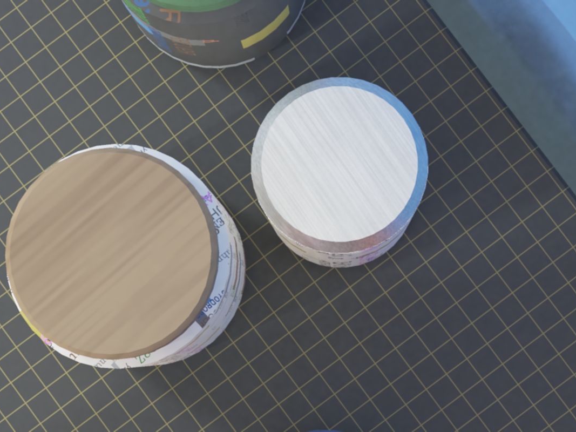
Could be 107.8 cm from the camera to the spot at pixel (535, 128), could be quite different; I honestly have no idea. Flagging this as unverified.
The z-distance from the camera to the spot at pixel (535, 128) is 87.2 cm.
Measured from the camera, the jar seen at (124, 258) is 63.1 cm away.
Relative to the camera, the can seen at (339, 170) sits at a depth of 64.5 cm.
